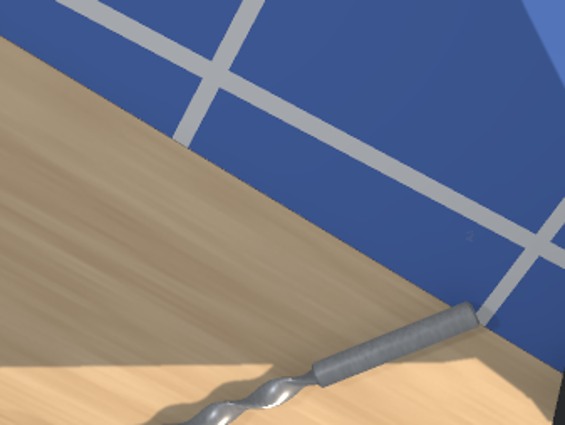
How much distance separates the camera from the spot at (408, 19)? Roughly 3.7 inches from the viewpoint.
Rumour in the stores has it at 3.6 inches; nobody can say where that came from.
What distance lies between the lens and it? About 3.7 inches.
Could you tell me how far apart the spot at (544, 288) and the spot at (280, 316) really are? Looks like 1.6 inches.
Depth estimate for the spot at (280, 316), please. The spot at (280, 316) sits about 4.3 inches away.
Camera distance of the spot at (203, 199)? Depth: 4 inches.
